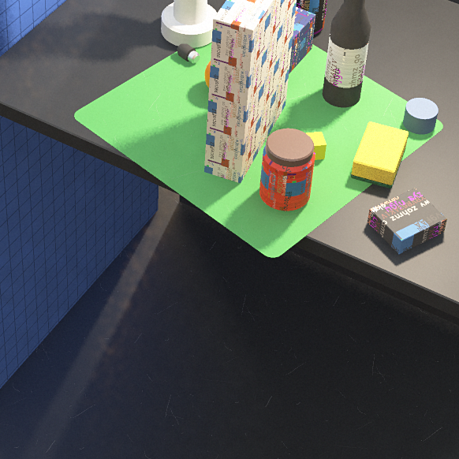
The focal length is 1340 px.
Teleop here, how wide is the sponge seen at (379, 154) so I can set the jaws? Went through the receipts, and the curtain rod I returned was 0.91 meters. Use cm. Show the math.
Distance ≈ 194.6 cm
Edges: (359, 148), (399, 161)
Size in the image = √((399 − 359)² + (161 − 148)²) = 42 px
Real size = distance × size in the image ÷ focal length = 194.6 × 42 ÷ 1340 = 6.1 cm
